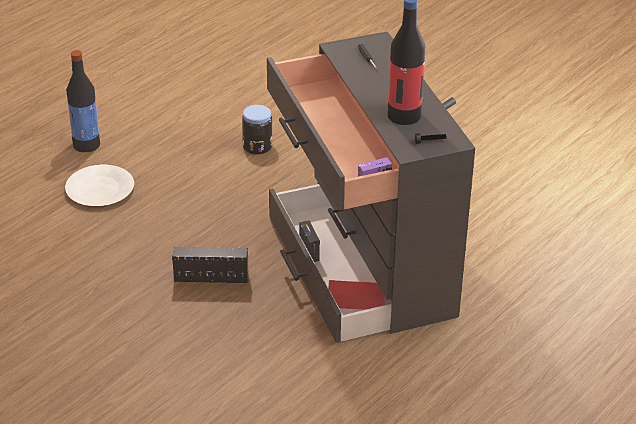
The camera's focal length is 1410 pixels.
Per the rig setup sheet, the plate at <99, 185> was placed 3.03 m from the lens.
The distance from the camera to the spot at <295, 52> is 3.46 m.
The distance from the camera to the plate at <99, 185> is 3.03 m.
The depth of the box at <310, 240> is 2.8 m.
